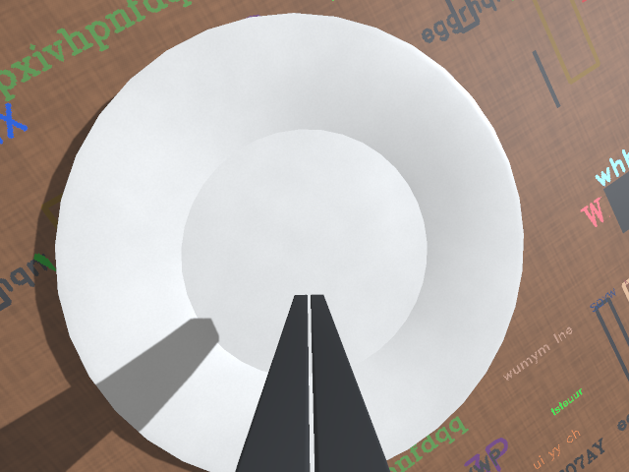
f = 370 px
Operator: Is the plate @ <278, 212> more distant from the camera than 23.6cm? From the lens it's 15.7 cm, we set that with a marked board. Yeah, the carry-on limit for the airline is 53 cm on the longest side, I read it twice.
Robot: No.
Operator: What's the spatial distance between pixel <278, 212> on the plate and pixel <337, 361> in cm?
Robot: 8.2cm.
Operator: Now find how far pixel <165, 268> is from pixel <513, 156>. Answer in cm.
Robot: 16.6cm.
